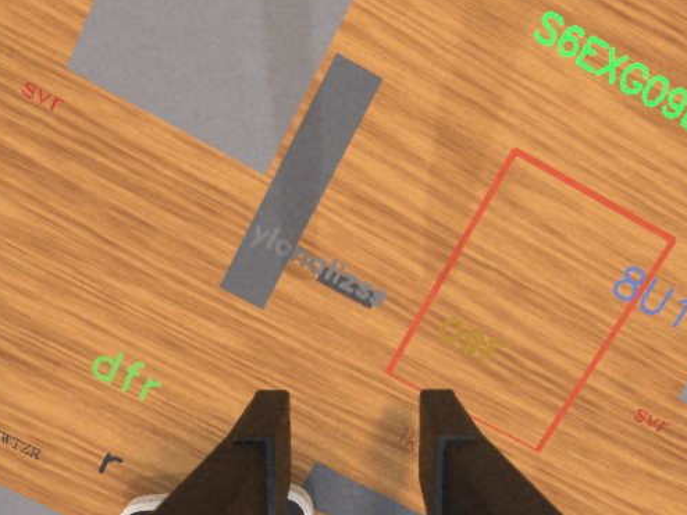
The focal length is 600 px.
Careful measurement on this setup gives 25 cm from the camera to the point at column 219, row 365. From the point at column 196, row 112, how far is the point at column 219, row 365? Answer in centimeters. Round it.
10 cm
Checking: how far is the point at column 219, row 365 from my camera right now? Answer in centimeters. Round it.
25 cm
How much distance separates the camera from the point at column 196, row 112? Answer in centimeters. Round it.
23 cm
